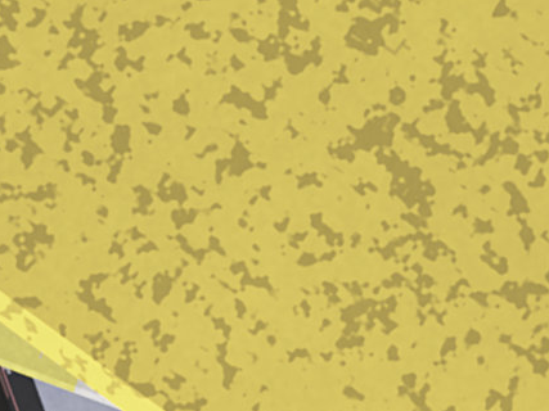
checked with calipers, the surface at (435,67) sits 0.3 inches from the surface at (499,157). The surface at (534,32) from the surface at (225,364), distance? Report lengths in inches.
1.2 inches

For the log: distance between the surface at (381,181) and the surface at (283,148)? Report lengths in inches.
0.3 inches

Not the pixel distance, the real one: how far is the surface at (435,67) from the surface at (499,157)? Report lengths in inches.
0.3 inches

